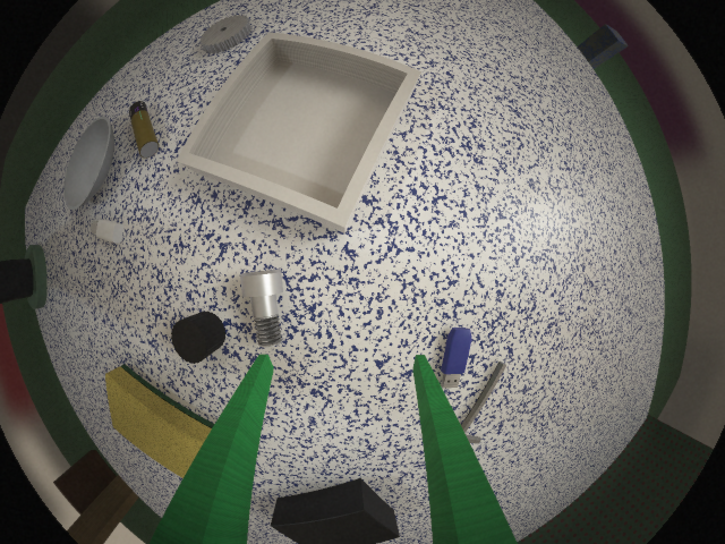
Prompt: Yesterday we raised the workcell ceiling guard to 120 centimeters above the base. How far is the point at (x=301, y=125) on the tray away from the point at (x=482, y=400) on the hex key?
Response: Around 23.8 centimeters.

